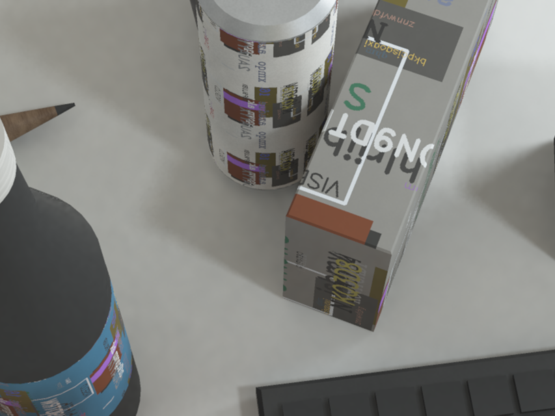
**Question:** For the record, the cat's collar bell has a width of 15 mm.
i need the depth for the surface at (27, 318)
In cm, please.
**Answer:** Looks like 39.5 centimeters.

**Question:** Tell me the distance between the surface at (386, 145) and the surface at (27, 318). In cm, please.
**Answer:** That's roughly 16.4 centimeters.

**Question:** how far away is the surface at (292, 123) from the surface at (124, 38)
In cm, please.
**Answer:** Close to 12.7 centimeters.

